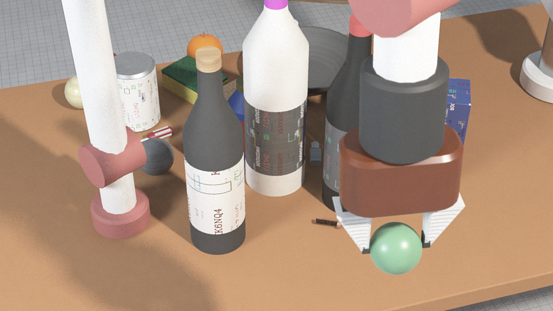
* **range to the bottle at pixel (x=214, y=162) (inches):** 42.3
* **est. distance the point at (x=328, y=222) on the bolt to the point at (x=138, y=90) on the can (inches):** 14.2
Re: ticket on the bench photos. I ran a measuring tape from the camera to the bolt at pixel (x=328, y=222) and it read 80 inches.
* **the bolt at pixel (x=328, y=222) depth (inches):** 80
